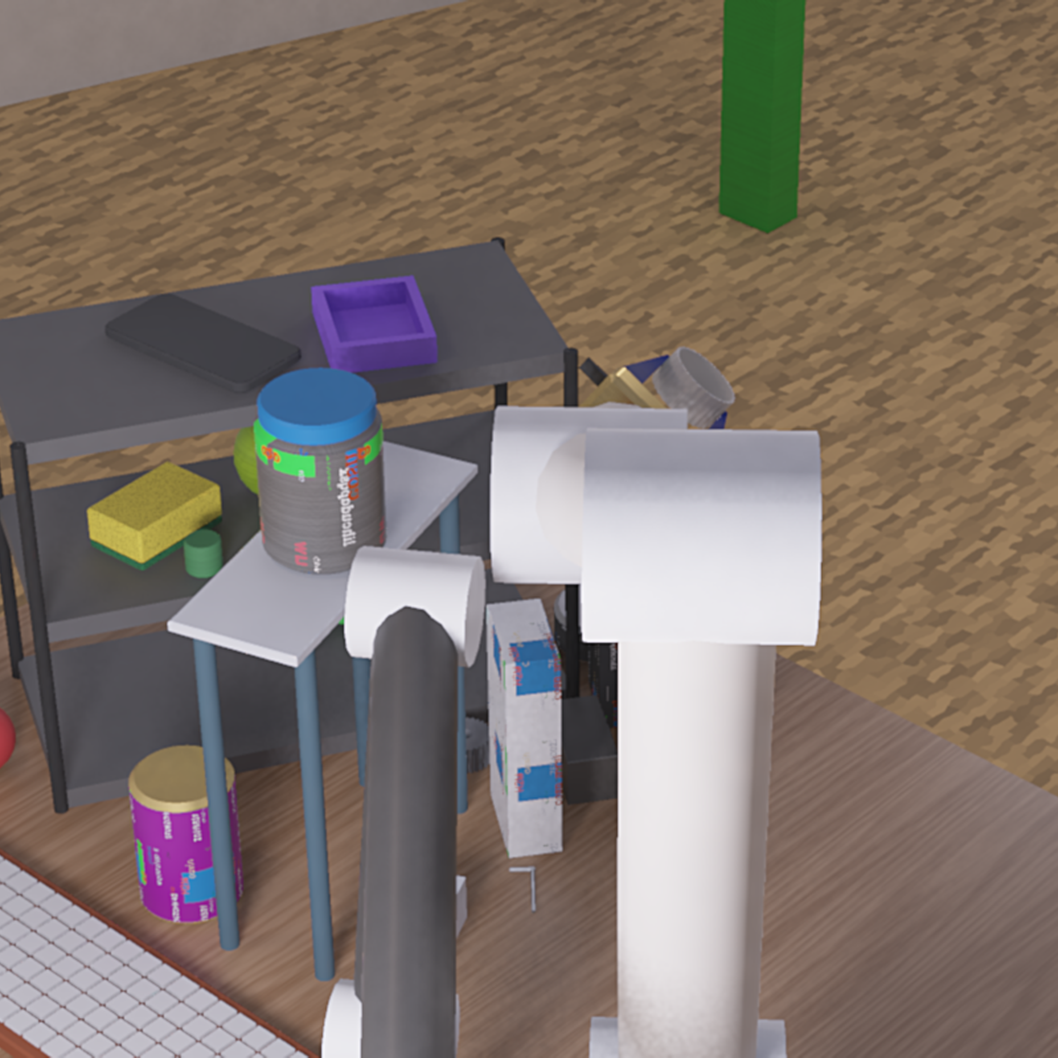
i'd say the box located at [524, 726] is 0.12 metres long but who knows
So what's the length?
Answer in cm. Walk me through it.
Distance ≈ 227.4 cm
Opposite edges: (522, 601), (528, 855)
Apparent span = √((528 - 522)² + (855 - 601)²) = 254 px
Focal length ≈ 3120 px
Real span = distance · apparent span / focal length = 227.4 · 254 / 3120 = 18.5 cm
